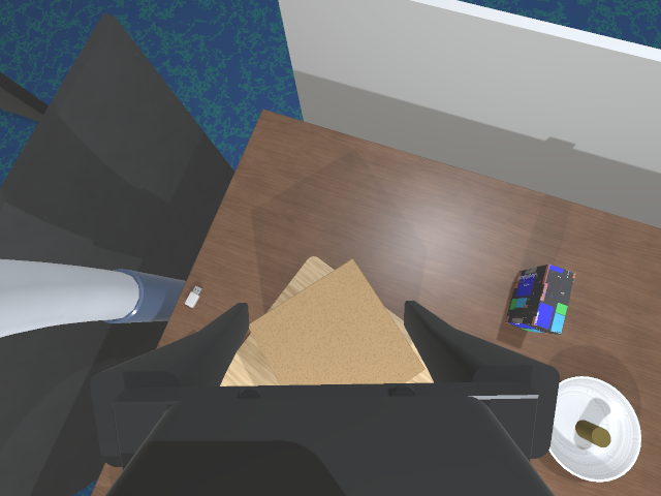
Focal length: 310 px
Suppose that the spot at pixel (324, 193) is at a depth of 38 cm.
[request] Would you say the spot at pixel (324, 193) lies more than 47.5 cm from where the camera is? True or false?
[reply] False.
